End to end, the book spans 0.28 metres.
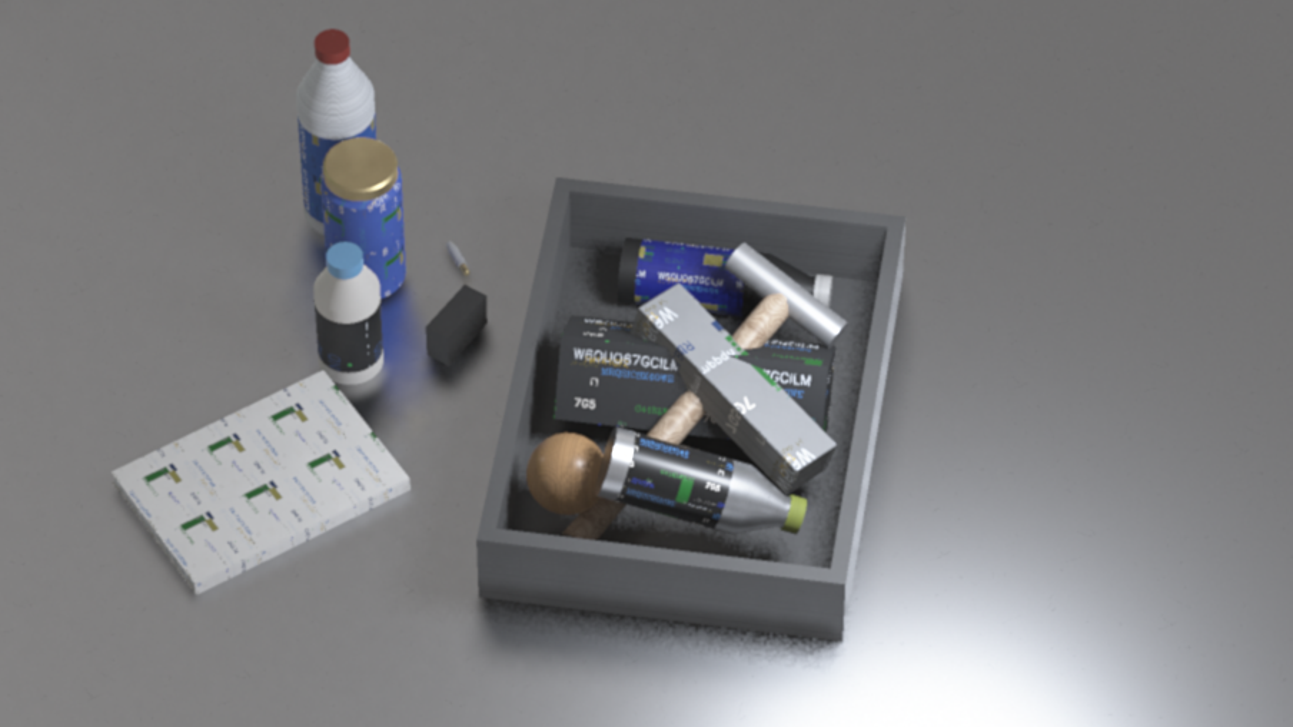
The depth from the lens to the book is 6.19 metres.
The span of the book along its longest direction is 0.28 metres.
